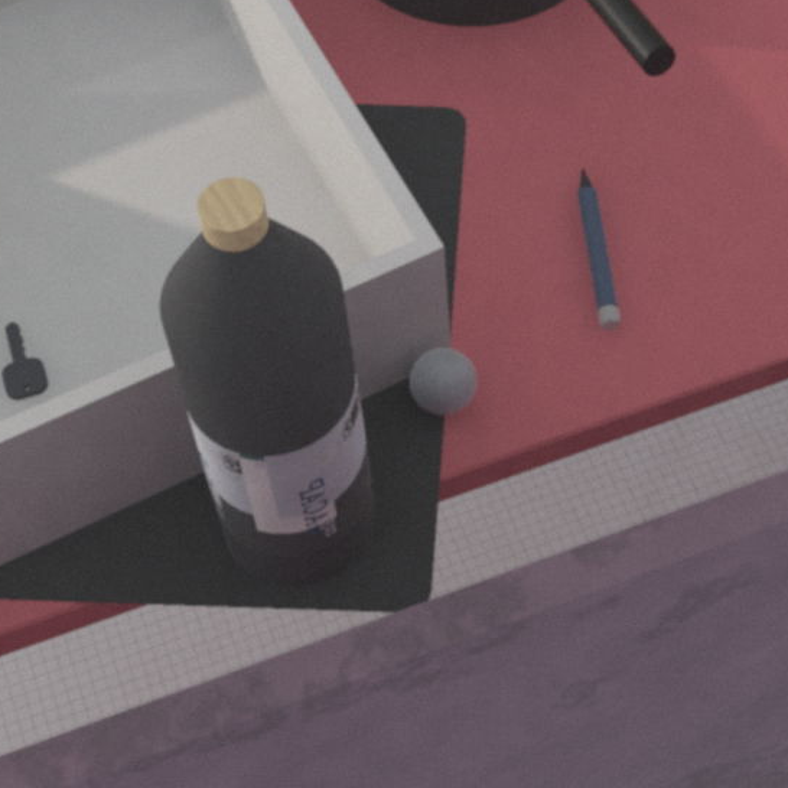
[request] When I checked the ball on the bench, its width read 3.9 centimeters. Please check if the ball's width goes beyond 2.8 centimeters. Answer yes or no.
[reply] yes
